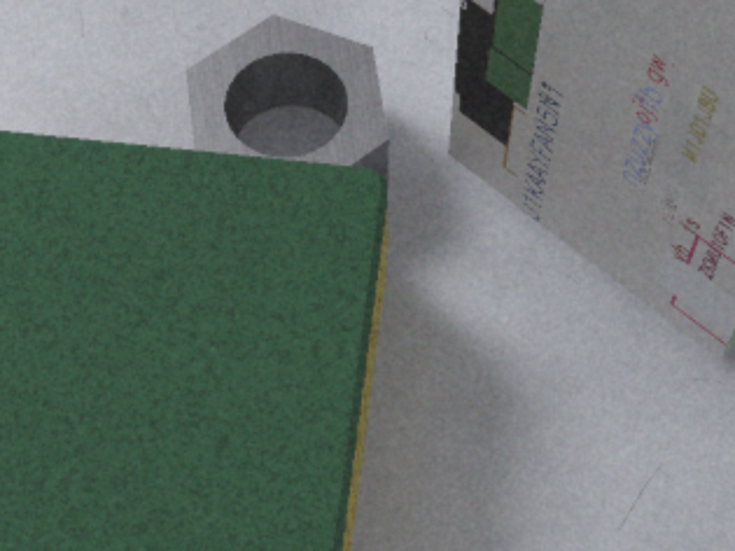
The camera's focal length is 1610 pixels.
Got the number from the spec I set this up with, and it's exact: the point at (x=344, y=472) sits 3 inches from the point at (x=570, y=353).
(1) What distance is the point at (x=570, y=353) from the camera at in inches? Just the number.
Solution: 13.9
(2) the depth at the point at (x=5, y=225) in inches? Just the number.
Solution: 12.6
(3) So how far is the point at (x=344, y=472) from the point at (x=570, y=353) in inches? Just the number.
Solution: 3
